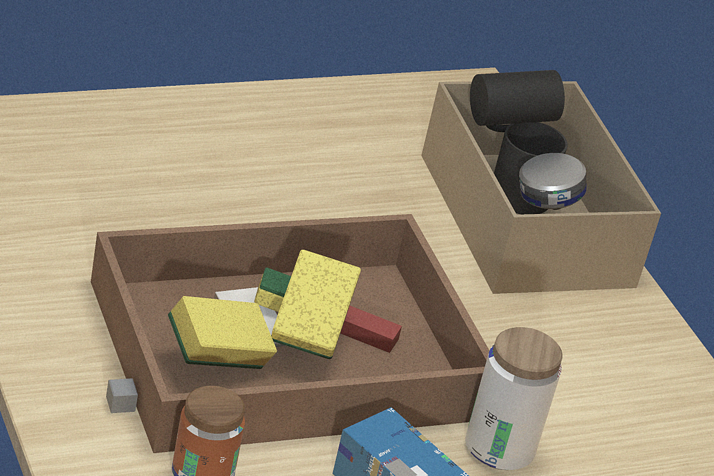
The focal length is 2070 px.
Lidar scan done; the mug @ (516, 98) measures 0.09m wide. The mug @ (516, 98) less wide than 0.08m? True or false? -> false
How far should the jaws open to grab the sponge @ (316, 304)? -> 0.1m
